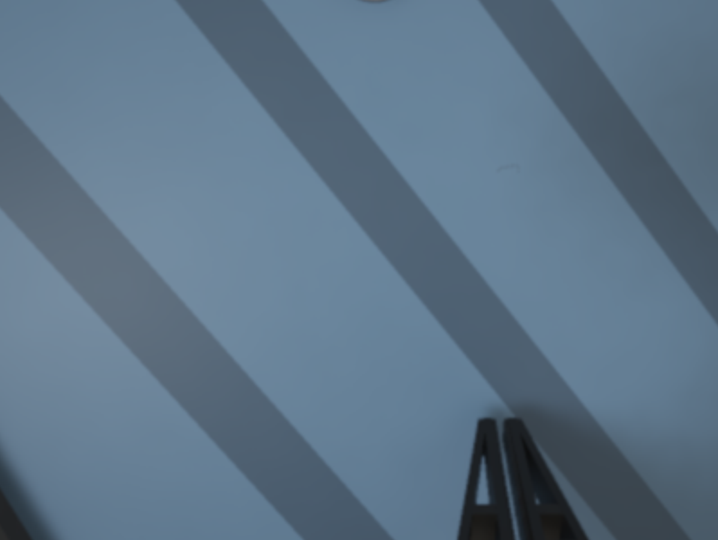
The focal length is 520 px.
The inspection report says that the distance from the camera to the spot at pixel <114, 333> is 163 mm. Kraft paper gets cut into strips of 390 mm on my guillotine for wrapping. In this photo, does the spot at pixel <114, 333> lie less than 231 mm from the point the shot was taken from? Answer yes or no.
Yes.

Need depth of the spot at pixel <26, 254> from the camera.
161 mm.

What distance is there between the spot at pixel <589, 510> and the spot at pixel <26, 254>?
188 mm.

